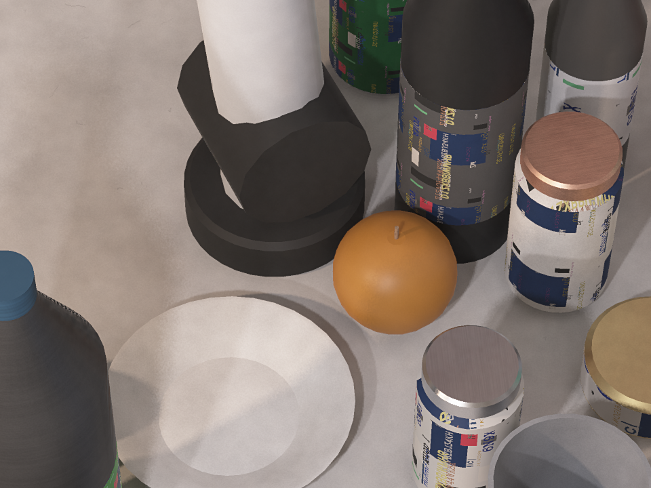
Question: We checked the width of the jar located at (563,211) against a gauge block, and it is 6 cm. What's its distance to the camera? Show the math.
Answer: Real size ≈ 6.0 cm, as given
Opposite edges: (511, 206), (616, 217)
Size in the image = √((616 - 511)² + (217 - 206)²) = 106 px
Focal length ≈ 2470 px
Distance = focal length × real size / size in the image = 2470 × 6.0 / 106 = 139.8 cm
